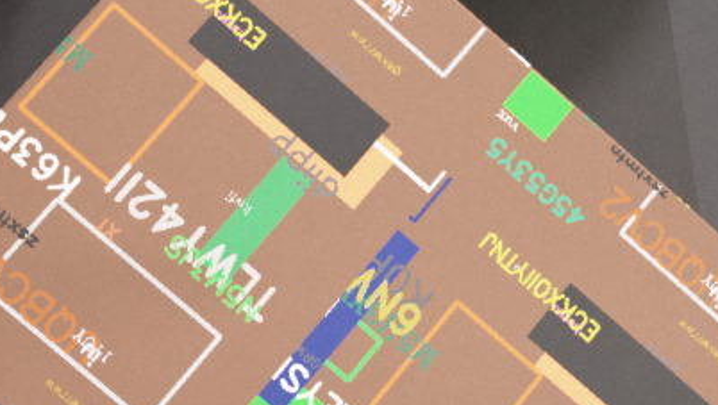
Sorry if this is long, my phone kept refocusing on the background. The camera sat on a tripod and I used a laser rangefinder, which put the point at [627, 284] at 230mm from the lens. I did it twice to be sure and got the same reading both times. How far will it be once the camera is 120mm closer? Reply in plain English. It works out to 110mm.
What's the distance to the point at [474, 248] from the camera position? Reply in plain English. The point at [474, 248] sits 225mm from the camera.
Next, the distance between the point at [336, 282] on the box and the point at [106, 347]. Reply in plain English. The Euclidean distance from the point at [336, 282] on the box to the point at [106, 347] measures 51mm.
